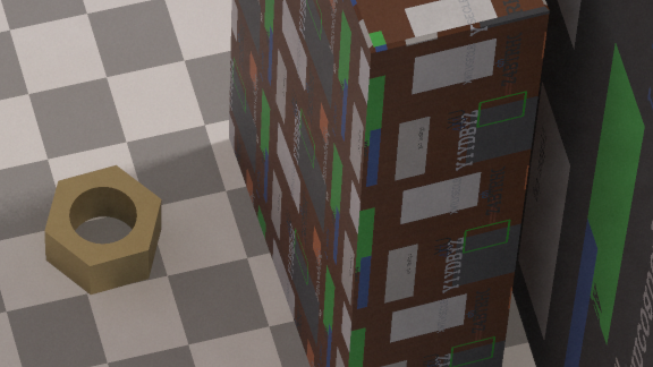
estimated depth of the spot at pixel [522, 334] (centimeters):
101.4
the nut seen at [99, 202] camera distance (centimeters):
102.3
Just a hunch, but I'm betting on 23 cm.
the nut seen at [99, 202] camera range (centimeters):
102.3
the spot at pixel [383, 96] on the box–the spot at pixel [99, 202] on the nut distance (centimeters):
17.1
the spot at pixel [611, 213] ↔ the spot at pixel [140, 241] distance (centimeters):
15.3
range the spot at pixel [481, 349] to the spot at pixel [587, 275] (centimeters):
4.8
